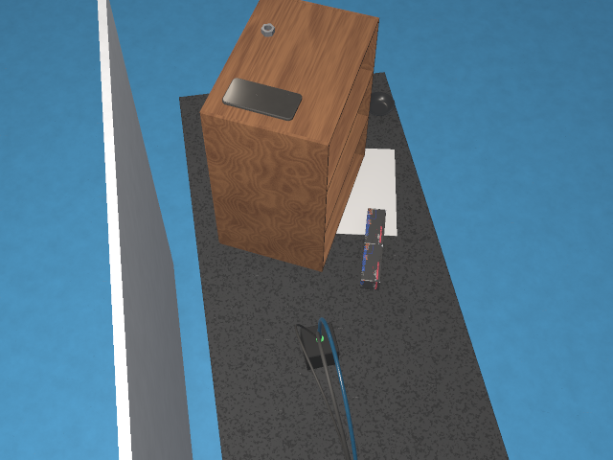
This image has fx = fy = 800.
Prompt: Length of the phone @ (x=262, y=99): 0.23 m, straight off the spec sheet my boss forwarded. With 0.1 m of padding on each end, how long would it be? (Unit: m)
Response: 0.43

